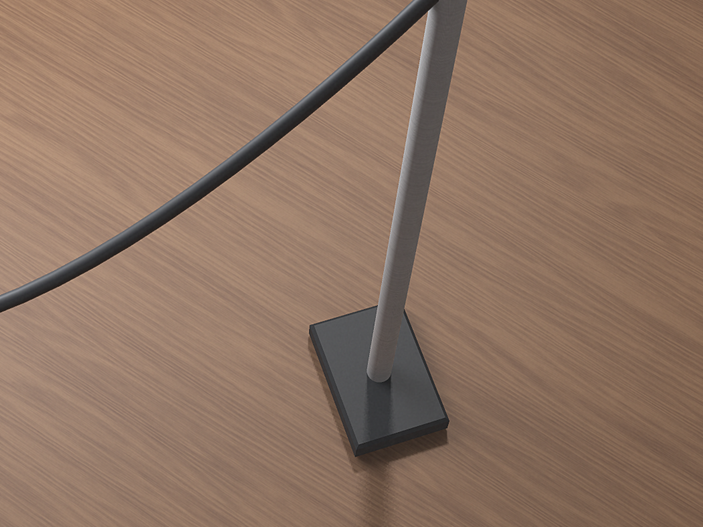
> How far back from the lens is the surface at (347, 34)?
1.059 m
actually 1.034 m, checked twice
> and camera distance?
1.034 m
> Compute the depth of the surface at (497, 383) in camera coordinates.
0.931 m
